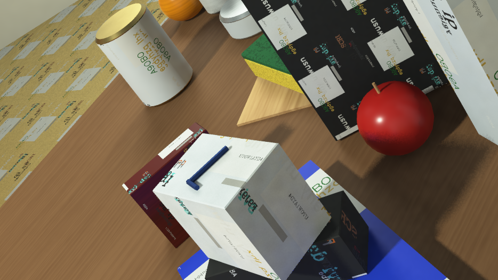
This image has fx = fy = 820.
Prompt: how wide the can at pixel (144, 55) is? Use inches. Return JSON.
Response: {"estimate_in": 2.9}

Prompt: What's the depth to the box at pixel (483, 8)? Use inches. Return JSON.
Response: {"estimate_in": 20.5}

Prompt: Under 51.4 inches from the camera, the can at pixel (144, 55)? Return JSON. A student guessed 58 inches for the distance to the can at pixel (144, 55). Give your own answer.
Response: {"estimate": true}

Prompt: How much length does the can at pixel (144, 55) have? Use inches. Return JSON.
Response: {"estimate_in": 4.9}

